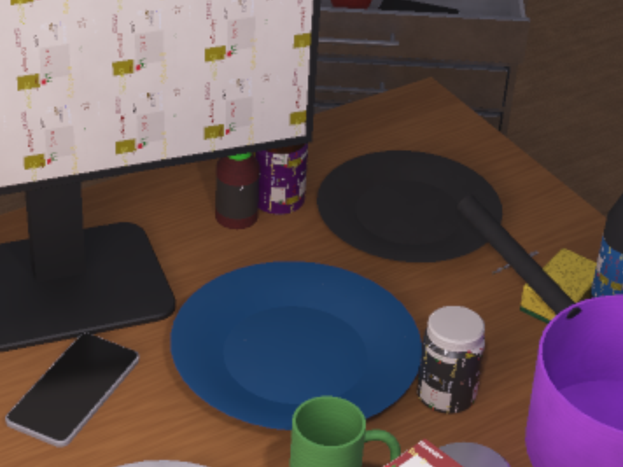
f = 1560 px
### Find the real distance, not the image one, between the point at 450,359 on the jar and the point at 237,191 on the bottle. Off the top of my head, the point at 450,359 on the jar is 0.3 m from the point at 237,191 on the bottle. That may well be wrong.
0.36 m

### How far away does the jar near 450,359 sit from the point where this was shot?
1.52 m

